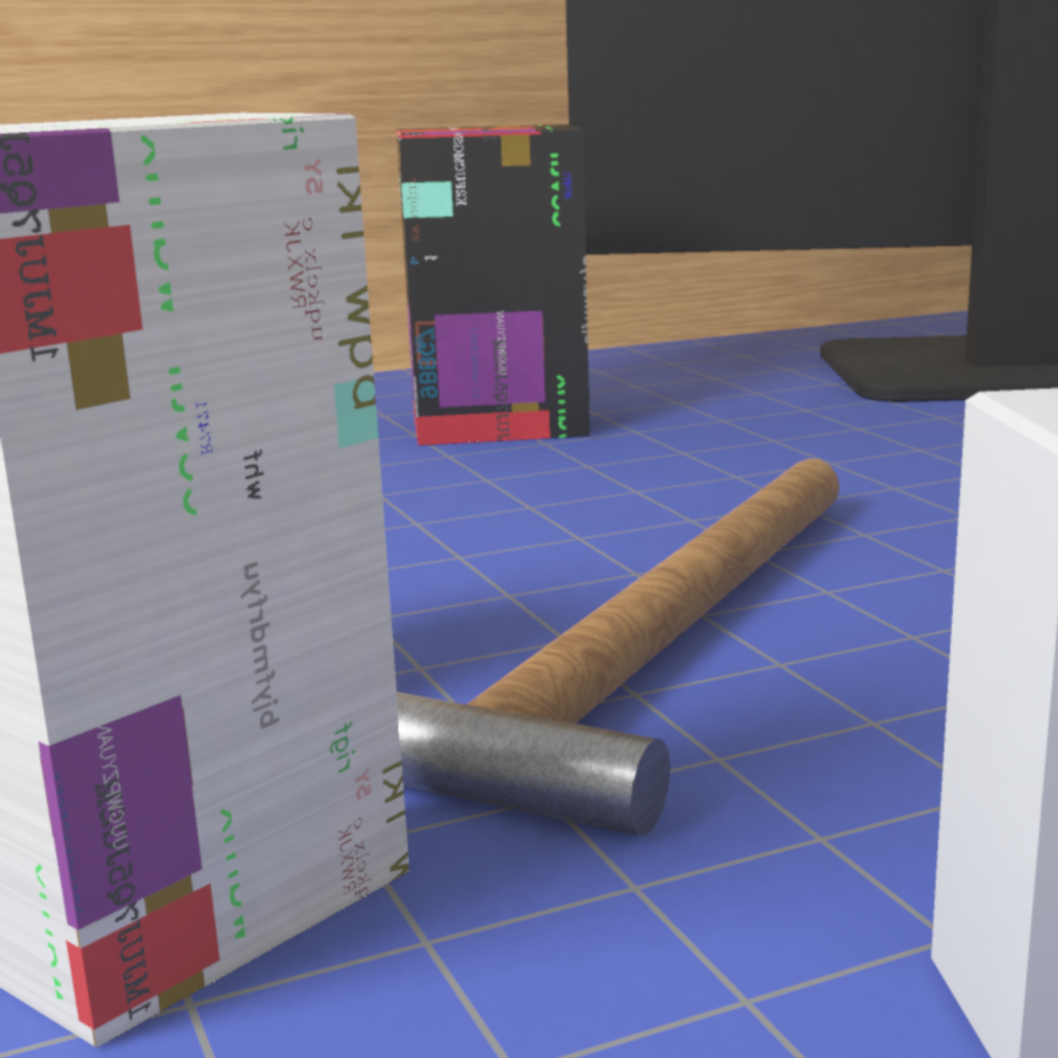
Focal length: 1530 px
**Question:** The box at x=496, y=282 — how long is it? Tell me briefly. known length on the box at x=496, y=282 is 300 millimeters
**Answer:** 300 millimeters, as you mentioned.

